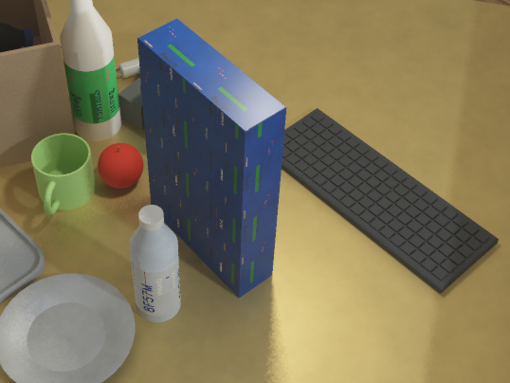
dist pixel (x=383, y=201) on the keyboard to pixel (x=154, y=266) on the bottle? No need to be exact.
39 cm.
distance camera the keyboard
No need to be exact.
132 cm.
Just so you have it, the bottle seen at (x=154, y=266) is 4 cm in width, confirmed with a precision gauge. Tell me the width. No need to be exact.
4 cm.
